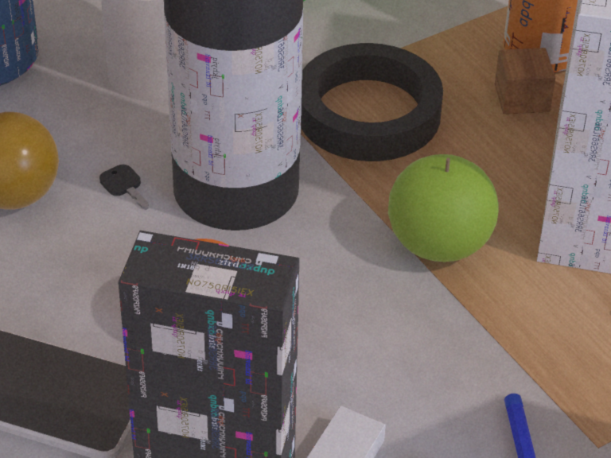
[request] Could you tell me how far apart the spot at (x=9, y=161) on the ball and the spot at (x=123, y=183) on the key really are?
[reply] 9.4 centimeters
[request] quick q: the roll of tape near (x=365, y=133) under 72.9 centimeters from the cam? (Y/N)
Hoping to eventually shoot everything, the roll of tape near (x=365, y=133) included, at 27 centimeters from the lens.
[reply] N
